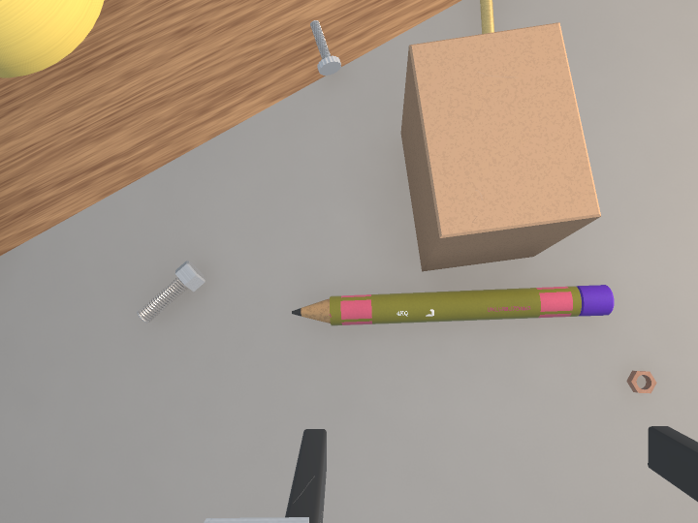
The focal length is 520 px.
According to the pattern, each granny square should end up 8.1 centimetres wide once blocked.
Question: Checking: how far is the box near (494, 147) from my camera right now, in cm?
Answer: 18 centimetres

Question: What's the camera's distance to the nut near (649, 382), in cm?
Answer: 23.7 centimetres

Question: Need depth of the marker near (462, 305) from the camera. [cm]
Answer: 23.7 centimetres

